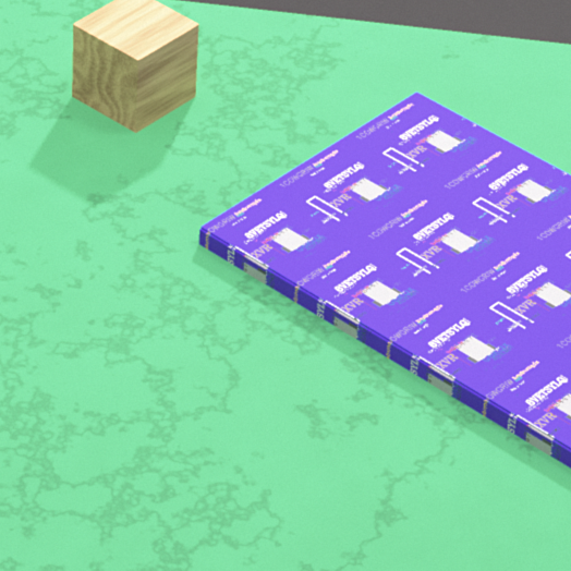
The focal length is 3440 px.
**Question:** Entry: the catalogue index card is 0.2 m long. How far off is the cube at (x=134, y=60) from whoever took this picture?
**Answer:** Relative to the camera, the cube at (x=134, y=60) sits at a depth of 1.54 m.

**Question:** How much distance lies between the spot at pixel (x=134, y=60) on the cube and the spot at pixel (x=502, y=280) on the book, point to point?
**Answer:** The segment joining the spot at pixel (x=134, y=60) on the cube and the spot at pixel (x=502, y=280) on the book has a length of 0.2 m.

